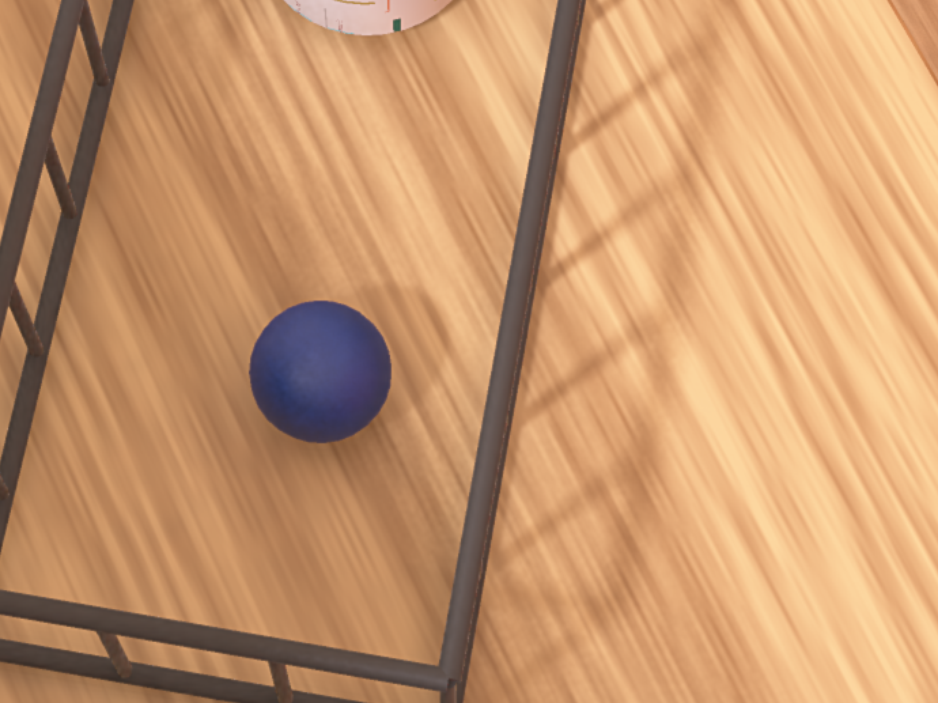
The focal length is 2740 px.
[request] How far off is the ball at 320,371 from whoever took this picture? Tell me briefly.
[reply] 80.2 centimeters.
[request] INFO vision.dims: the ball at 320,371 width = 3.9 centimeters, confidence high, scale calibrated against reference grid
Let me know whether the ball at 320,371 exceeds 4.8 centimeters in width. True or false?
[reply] false
